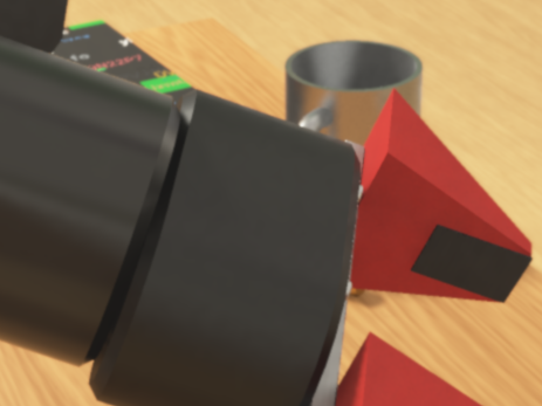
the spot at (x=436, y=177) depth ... 15.7 inches
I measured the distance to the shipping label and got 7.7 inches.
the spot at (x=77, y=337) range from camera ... 13.8 inches
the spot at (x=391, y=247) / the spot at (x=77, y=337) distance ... 3.8 inches
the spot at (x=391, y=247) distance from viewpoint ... 16.1 inches
